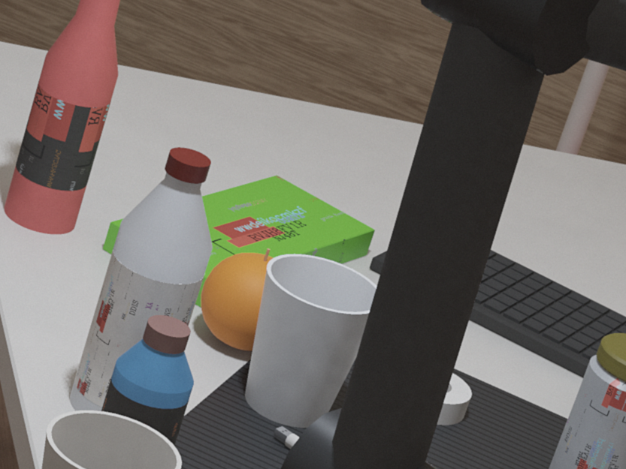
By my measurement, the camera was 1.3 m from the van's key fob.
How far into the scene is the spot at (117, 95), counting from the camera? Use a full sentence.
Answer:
The camera sees the spot at (117, 95) at a depth of 2.51 m.
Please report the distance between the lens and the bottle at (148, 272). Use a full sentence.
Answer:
The camera sees the bottle at (148, 272) at a depth of 1.87 m.
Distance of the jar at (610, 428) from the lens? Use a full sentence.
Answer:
The camera is separated from the jar at (610, 428) by 1.97 m.
